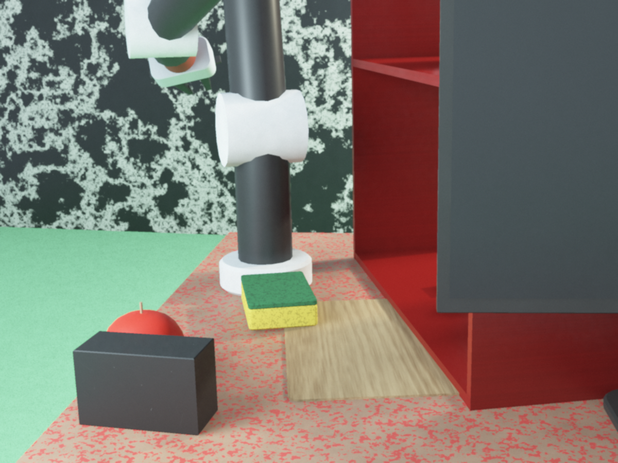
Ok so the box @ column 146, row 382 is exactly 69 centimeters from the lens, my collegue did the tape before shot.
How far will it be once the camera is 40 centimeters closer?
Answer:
It works out to 29 centimeters.
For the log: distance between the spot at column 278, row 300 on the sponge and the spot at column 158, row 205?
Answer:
Straight line: 348.9 centimeters.
